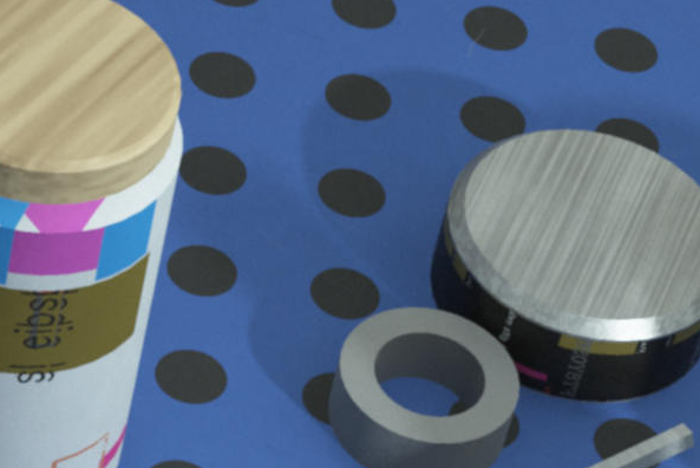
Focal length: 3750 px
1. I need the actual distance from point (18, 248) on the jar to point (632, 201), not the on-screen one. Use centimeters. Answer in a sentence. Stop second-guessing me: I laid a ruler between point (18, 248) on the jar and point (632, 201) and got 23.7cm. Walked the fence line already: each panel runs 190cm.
The stated value is 23.7cm.
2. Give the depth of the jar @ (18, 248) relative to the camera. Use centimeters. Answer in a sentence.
It's 92.6cm away.
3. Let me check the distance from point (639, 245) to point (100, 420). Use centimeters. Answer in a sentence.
It comes to 18.3cm.
